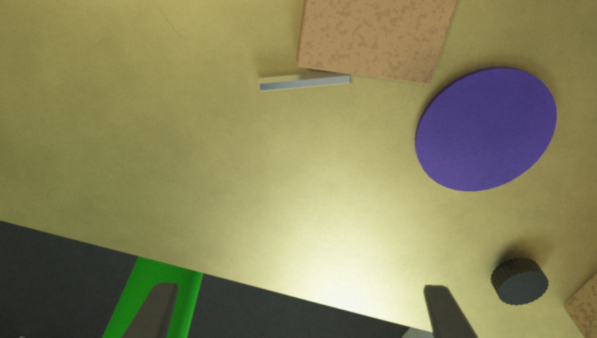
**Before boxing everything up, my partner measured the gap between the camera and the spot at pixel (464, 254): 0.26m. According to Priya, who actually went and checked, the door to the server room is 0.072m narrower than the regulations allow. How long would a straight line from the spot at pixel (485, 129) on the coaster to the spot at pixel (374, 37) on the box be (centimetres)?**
8.2 cm.

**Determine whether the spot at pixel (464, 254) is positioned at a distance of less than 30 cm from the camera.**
Yes.

